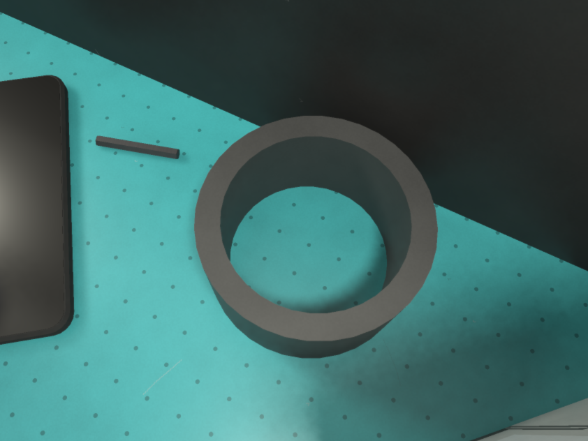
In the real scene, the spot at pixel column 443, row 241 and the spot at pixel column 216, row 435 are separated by 13.9 centimeters, point to point.
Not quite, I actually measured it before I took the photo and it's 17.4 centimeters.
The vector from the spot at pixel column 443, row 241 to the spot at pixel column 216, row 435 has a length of 17.4 centimeters.
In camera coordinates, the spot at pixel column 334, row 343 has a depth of 24 centimeters.
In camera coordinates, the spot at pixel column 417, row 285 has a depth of 24.1 centimeters.
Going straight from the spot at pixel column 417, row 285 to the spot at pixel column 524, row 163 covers 8.1 centimeters.
